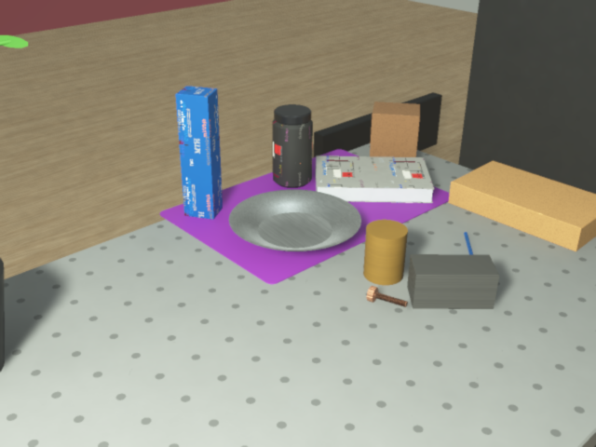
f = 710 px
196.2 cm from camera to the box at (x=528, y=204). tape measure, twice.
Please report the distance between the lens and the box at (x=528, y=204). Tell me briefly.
The scene depth at the box at (x=528, y=204) is 196.2 cm.
